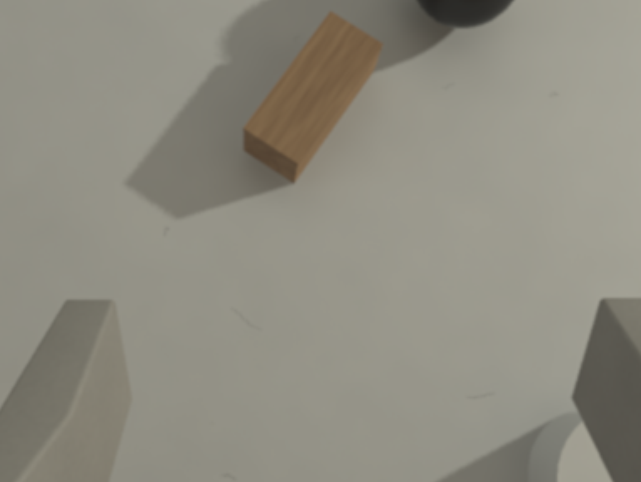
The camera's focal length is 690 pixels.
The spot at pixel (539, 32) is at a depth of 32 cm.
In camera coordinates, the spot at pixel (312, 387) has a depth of 27 cm.
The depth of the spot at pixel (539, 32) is 32 cm.
